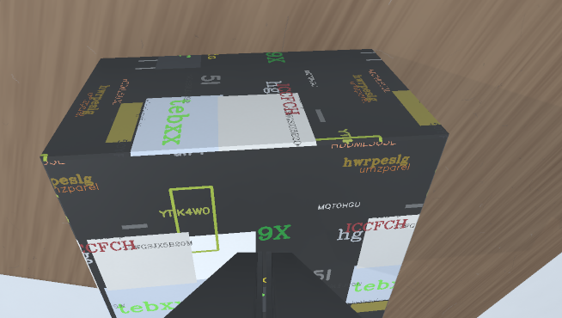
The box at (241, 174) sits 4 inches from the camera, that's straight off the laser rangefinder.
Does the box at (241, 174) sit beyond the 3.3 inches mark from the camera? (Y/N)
Y
